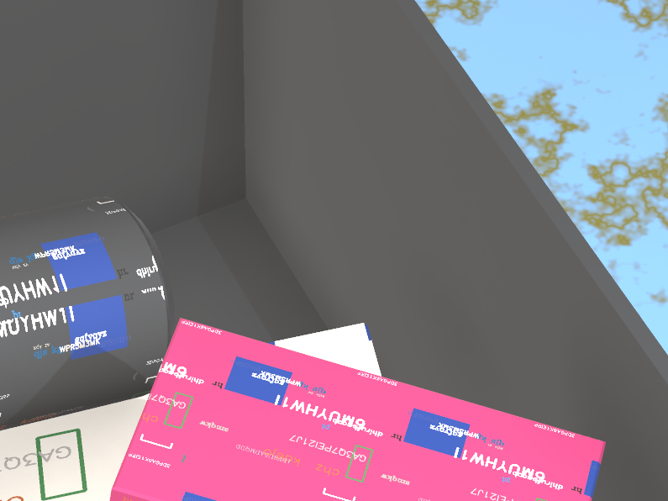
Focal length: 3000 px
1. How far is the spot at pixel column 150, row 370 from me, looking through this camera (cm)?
95.2
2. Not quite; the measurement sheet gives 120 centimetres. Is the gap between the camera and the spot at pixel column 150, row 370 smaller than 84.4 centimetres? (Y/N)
N
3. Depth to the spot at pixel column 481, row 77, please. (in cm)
152.5
